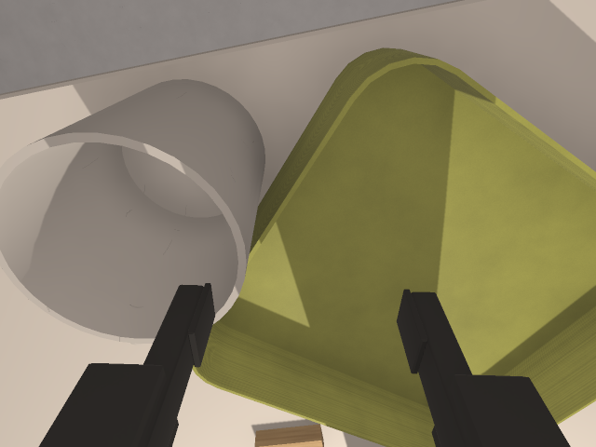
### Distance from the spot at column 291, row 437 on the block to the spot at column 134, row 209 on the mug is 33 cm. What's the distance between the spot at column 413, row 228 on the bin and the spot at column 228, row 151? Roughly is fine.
~18 cm

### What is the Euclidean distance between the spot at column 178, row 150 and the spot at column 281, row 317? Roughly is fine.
~24 cm

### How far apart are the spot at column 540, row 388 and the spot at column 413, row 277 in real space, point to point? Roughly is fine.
~18 cm

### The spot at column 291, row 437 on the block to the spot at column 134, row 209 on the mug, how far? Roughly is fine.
33 cm

